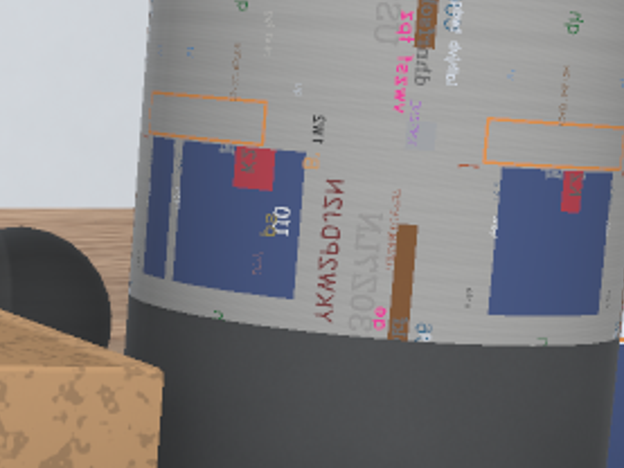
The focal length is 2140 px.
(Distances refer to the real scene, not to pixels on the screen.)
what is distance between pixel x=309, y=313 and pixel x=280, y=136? 29 mm or so.
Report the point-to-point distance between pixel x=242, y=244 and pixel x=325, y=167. Roughly 19 mm in a straight line.
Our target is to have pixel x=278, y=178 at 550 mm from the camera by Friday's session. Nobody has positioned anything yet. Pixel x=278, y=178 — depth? Its depth is about 347 mm.
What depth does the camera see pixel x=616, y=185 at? It's roughly 365 mm from the lens.
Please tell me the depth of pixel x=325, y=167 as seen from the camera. Around 344 mm.
